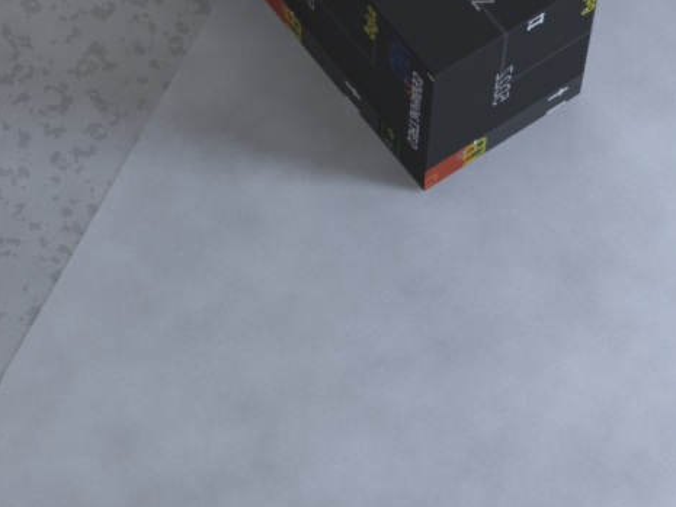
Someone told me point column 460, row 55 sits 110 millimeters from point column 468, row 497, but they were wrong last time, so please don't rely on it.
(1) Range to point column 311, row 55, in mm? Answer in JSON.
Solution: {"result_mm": 986}
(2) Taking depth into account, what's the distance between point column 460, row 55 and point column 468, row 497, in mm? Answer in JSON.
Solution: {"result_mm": 139}
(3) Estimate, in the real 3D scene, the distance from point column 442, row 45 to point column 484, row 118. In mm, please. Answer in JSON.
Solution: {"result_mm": 51}
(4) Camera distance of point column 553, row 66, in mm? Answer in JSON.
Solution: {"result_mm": 949}
